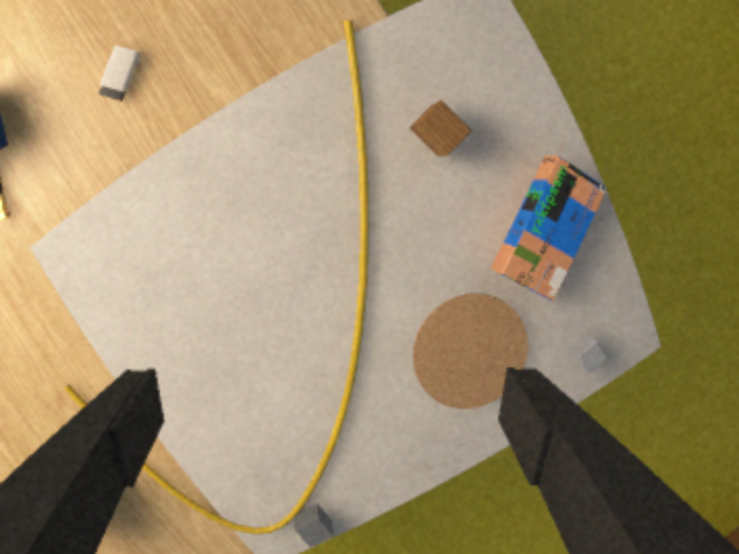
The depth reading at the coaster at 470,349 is 40 cm.
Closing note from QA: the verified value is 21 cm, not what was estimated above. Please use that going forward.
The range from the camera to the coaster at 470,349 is 21 cm.
